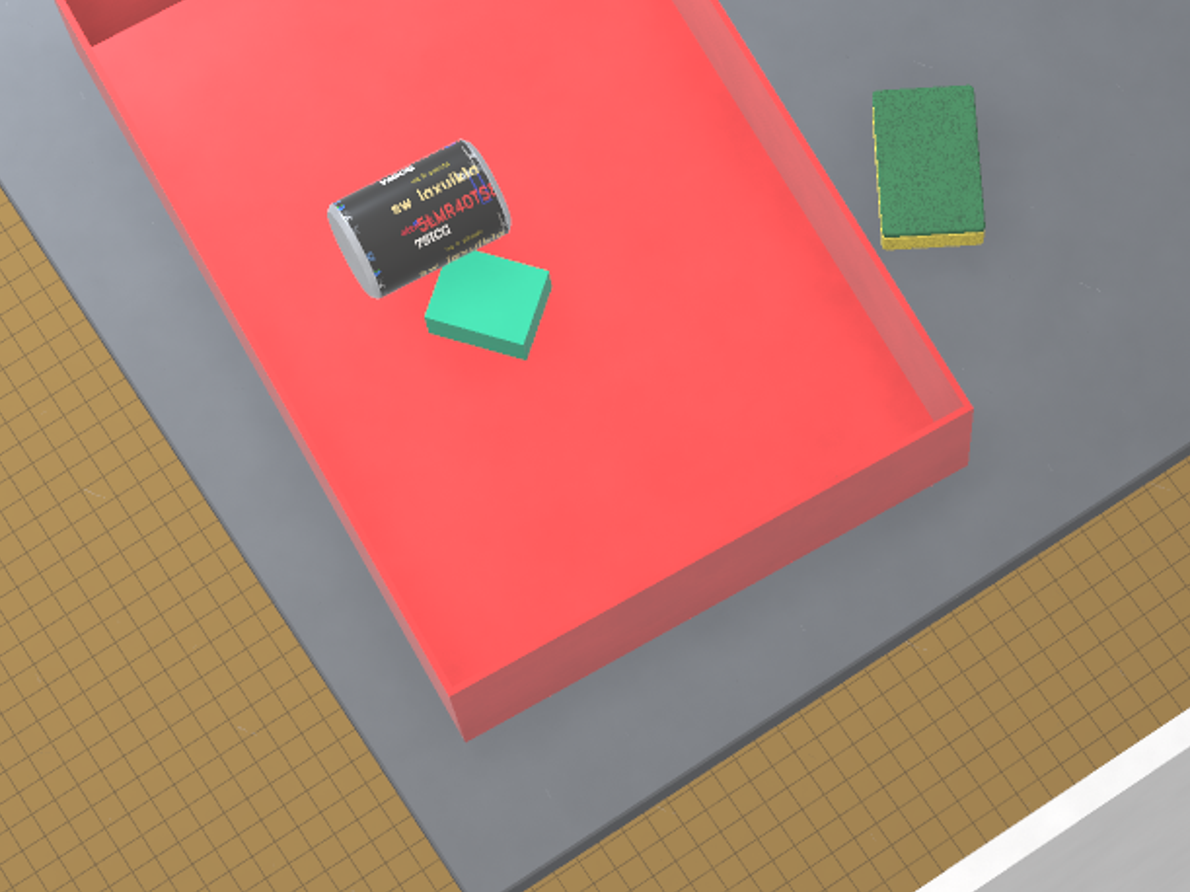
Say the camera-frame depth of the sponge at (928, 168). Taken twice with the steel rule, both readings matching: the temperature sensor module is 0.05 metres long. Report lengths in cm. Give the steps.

Actual size ≈ 11.8 cm
Edges: (923, 89), (934, 246)
Size in pixels = √((934 − 923)² + (246 − 89)²) = 157 px
Focal length ≈ 3910 px
Depth = focal length × actual size ÷ size in pixels = 3910 × 11.8 ÷ 157 = 293.9 cm
